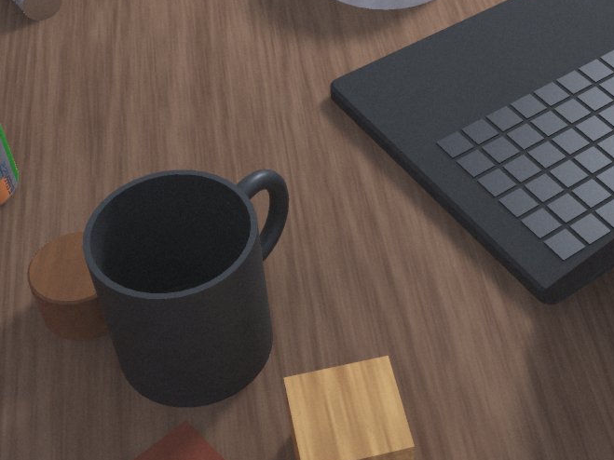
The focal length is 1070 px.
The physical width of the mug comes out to 7.6 centimeters.
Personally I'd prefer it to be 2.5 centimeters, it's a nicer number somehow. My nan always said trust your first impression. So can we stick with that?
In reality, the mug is 7.6 centimeters wide.
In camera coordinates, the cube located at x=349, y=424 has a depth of 45.6 centimeters.
